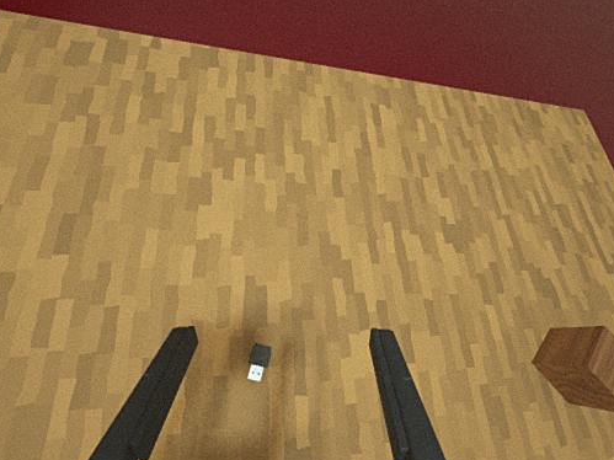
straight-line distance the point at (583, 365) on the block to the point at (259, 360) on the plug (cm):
33
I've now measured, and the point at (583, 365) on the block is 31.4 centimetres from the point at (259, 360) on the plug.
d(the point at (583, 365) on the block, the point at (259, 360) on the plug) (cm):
31.4
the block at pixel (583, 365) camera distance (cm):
27.8
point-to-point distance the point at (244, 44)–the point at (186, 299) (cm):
139.1
